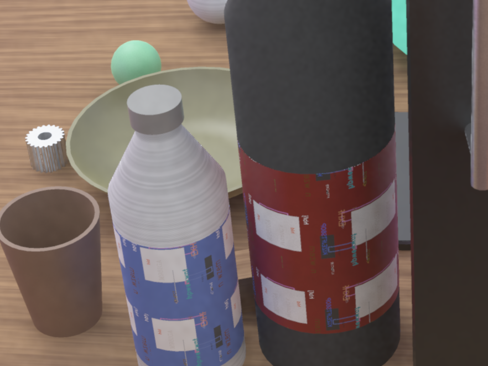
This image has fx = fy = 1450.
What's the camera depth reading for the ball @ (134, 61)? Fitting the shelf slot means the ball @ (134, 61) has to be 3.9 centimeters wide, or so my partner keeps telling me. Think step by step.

Physical size ~ 3.8 cm
Edge pixels: (111, 67), (157, 52)
Size in pixels = sqrt((157 - 111)**2 + (67 - 52)**2) = 48 px
Distance from the camera = focal length * physical size / size in pixels = 1450 * 3.8 / 48 = 114.8 cm
